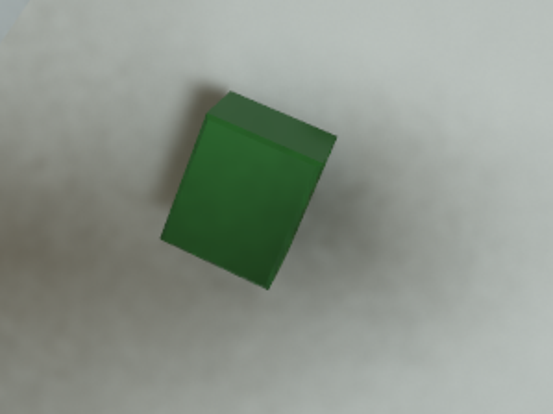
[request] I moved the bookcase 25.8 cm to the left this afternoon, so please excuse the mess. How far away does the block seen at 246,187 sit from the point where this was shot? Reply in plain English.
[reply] Roughly 21.6 cm.
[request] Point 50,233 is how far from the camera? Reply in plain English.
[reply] Approximately 25.8 cm.
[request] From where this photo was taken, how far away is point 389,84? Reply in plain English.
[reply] The depth is 22.6 cm.
